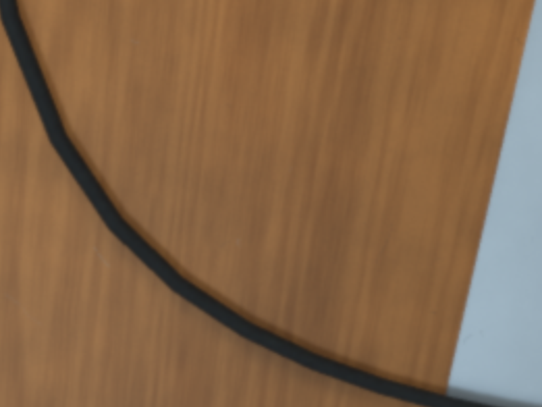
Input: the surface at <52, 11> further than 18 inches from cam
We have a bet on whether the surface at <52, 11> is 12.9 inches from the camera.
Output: no
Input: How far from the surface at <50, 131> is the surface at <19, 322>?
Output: From the surface at <19, 322> to the surface at <50, 131> it is 2.8 inches.
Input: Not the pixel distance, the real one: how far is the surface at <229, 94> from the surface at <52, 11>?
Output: Going straight from the surface at <229, 94> to the surface at <52, 11> covers 2.4 inches.
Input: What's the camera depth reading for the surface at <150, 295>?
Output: The depth of the surface at <150, 295> is 12.9 inches.
